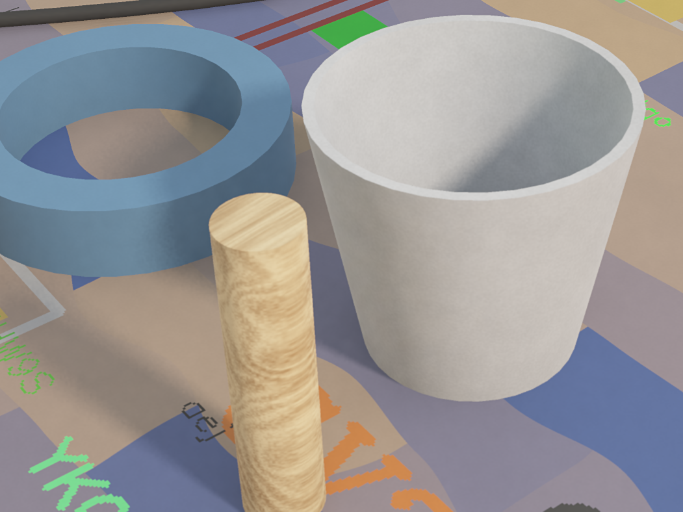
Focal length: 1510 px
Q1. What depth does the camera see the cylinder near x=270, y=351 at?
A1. 33.1 cm

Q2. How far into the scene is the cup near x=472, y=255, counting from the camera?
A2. 35.6 cm

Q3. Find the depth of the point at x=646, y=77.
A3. 52.1 cm

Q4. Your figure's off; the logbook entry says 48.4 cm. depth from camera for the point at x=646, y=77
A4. 48.4 cm

